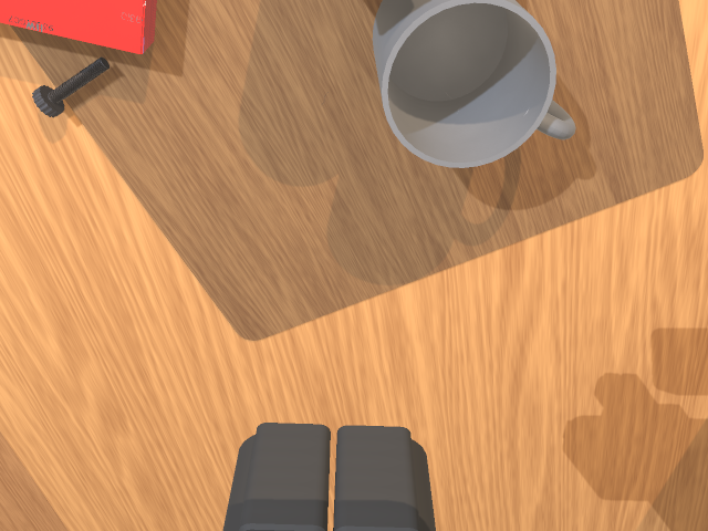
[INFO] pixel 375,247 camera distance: 19 inches.
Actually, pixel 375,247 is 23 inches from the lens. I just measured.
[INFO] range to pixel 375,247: 23 inches.
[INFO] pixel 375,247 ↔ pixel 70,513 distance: 21 inches.
